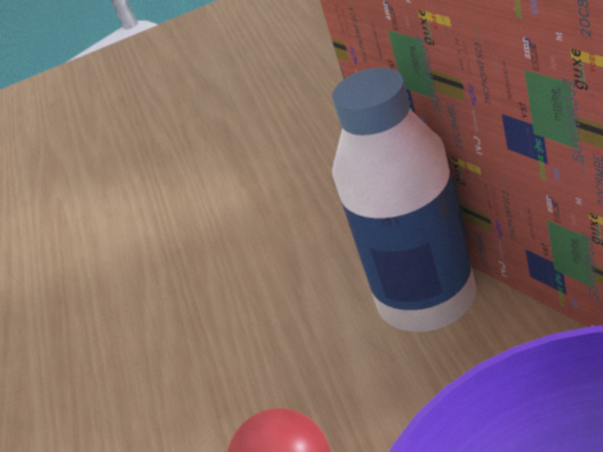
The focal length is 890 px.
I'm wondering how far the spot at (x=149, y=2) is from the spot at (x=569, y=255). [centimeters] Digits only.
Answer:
270.1
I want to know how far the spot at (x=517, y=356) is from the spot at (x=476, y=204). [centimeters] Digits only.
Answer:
9.4
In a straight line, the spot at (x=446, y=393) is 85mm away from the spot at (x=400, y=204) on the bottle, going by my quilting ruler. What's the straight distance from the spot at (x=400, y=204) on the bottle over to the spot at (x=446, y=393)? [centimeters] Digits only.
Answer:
8.5
